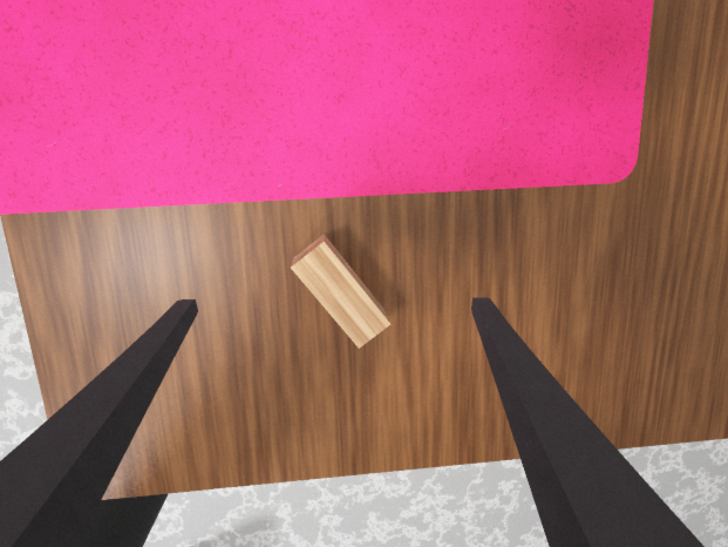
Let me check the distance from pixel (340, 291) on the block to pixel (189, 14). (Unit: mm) 169 mm
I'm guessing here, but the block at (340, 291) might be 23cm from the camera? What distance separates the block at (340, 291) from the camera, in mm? 236 mm
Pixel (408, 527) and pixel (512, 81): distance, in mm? 1338 mm
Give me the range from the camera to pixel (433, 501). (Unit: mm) 1246 mm
